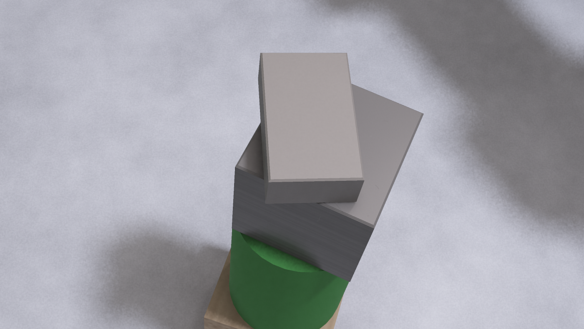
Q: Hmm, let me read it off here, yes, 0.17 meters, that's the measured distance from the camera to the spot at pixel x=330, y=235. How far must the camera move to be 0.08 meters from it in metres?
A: 0.09
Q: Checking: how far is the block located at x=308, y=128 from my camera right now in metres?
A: 0.156
